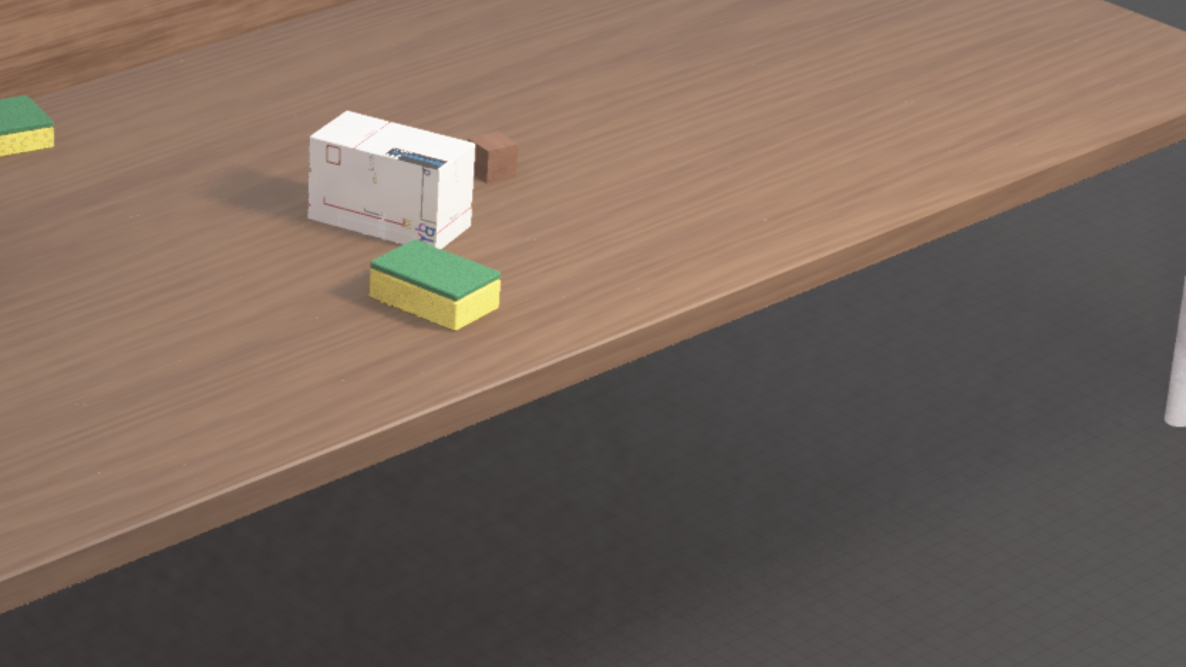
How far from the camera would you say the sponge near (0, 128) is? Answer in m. 3.14 metres
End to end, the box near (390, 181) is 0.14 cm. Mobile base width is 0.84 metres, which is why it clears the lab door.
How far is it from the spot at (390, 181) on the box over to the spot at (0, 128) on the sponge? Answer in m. 0.36 metres
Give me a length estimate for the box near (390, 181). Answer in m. 0.14 cm can't be right. It looks like about 0.14 metres.
